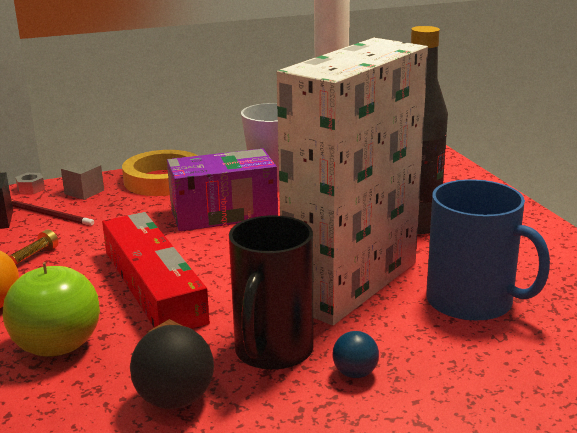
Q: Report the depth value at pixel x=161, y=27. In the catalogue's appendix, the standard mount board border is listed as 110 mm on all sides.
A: 5317 mm
